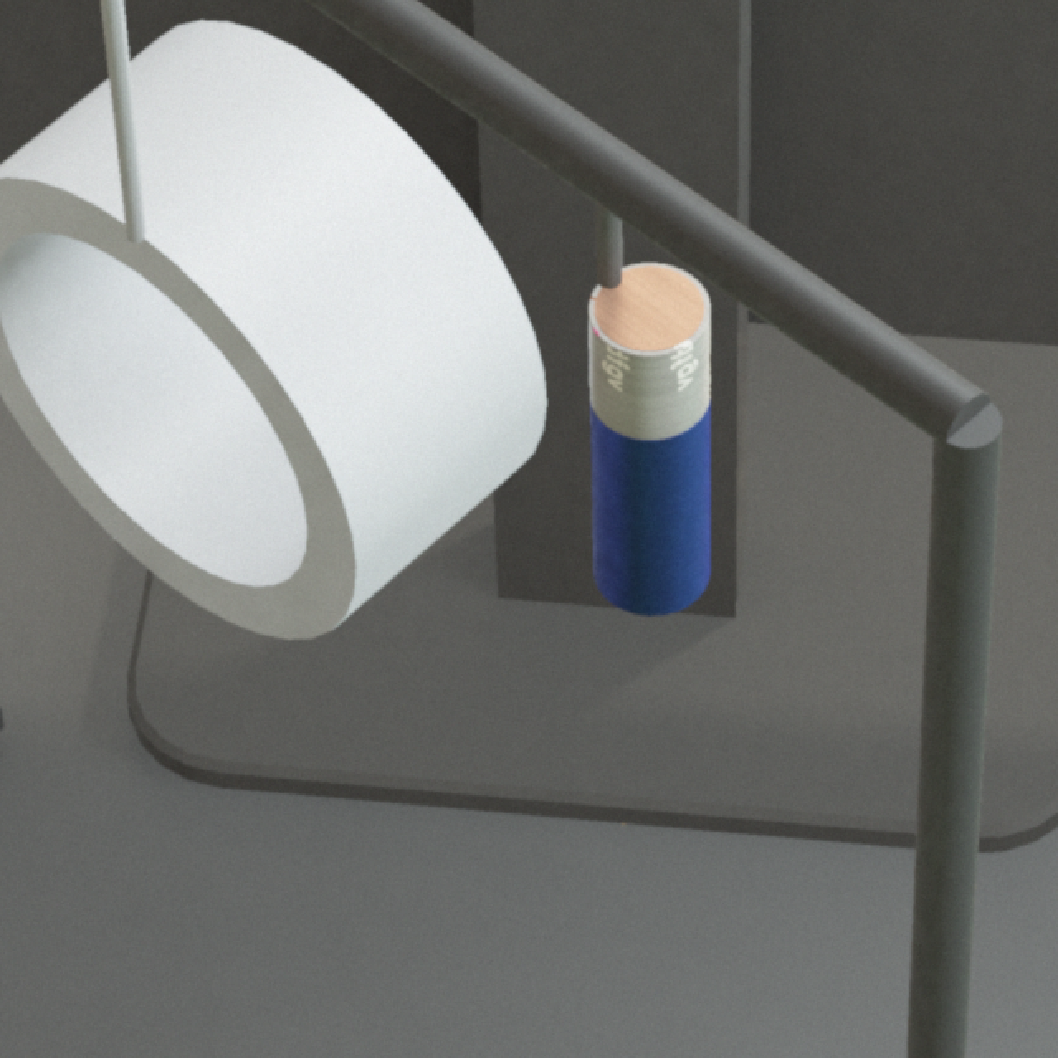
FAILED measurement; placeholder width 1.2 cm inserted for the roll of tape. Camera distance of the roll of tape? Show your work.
Physical size ~ 9.7 cm
Endpoints: (66, 114), (435, 539)
Apparent size = sqrt((435 - 66)**2 + (539 - 114)**2) = 563 px
Focal length ~ 6400 px
Distance from the camera = focal length * physical size / apparent size = 6400 * 9.7 / 563 = 110.3 cm
